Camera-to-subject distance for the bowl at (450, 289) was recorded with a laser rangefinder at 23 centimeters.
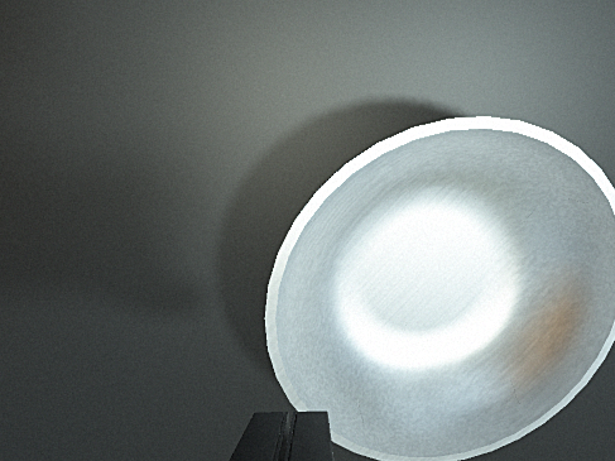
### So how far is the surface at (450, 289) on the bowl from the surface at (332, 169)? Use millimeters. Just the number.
79

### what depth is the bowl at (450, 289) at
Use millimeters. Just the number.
230

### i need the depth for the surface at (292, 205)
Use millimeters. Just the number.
214

